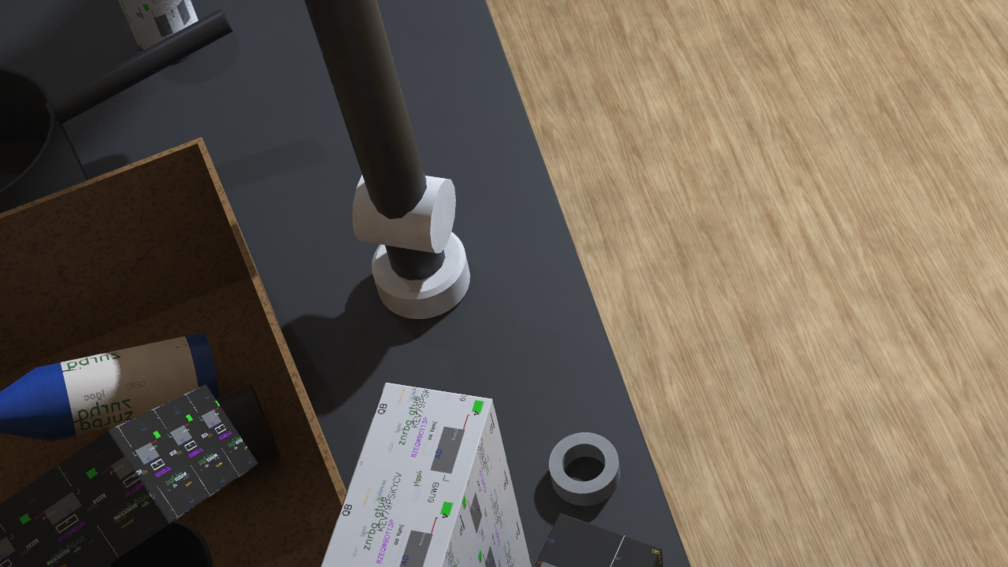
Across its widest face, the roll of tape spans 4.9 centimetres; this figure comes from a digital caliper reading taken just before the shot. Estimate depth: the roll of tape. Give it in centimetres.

108.8 centimetres

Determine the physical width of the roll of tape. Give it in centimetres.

4.9 centimetres

